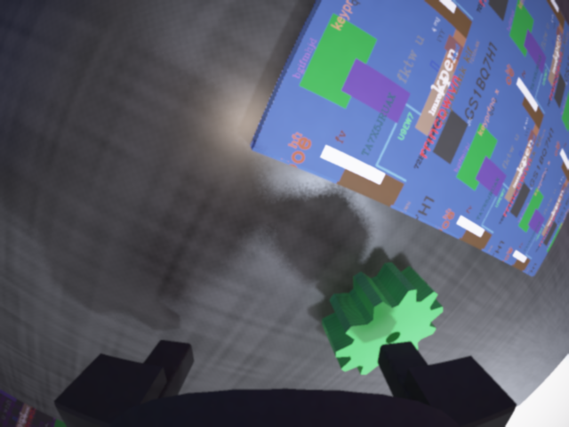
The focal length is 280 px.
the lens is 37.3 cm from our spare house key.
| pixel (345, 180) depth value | 8 cm |
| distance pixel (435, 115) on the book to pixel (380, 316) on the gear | 7.2 cm |
